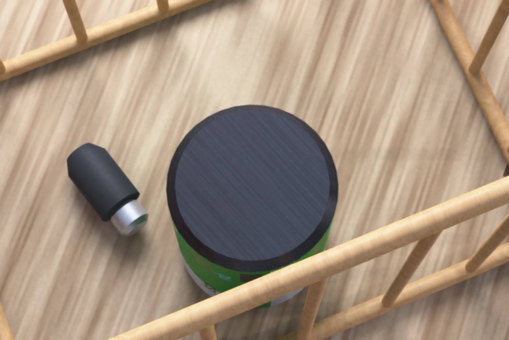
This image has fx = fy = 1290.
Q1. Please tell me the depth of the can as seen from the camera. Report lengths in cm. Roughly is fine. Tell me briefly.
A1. Measured from the camera, the can is 55 centimeters away.

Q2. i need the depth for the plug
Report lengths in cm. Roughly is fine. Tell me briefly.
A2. The plug sits 64 centimeters from the camera.

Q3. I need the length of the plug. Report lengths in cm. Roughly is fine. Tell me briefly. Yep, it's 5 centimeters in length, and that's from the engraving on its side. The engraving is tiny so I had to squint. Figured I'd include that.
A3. The overall length of the plug works out to 5 centimeters.

